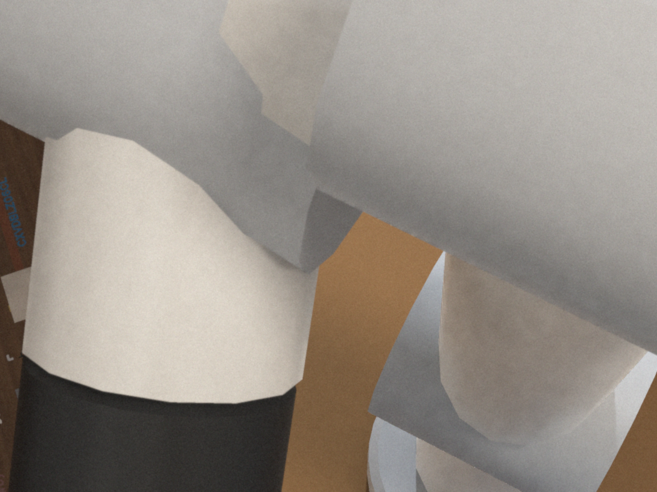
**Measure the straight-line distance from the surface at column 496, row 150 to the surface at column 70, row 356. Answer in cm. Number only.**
10.3

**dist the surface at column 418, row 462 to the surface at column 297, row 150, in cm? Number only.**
40.1

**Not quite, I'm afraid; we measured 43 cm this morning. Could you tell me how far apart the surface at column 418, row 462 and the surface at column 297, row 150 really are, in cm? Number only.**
43

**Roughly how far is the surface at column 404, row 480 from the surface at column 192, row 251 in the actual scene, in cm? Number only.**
42.4

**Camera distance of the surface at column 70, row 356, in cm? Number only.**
29.5

